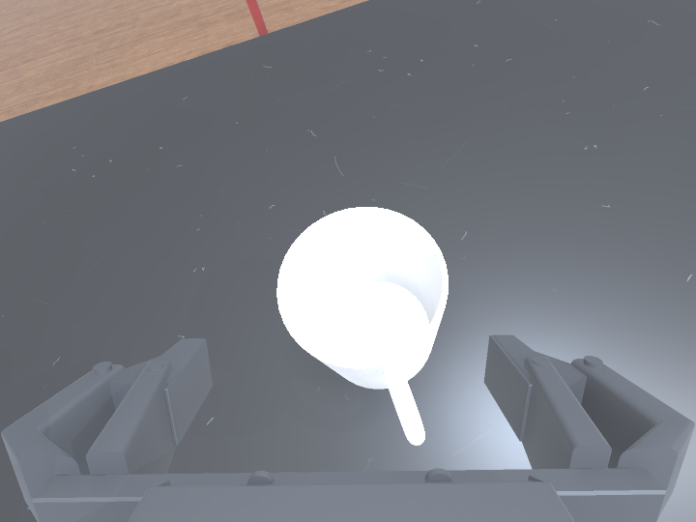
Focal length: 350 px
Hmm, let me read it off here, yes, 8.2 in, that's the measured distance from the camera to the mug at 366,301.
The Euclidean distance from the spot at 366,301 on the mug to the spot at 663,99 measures 9.6 in.
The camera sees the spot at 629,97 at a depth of 9.6 in.
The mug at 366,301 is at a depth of 8.2 in.
